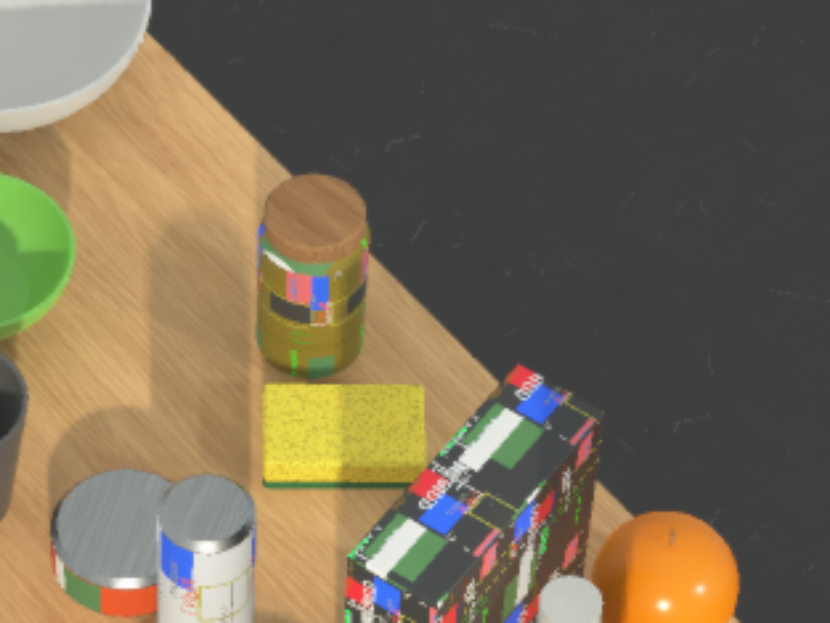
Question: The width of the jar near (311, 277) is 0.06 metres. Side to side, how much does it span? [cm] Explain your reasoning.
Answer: Actual size = 6.0 cm, as given
No estimate is needed, so the answer is 6.0 cm.
